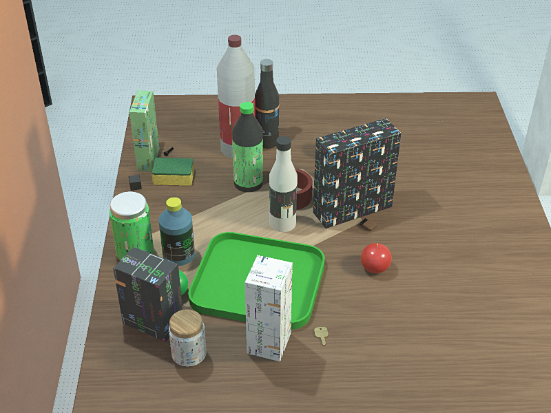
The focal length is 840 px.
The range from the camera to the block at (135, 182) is 1.96 m.
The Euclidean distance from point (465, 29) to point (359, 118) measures 2.03 m.
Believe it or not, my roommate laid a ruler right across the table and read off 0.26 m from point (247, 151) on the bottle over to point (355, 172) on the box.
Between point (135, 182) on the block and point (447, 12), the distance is 2.67 m.
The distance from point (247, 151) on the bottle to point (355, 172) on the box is 0.26 m.
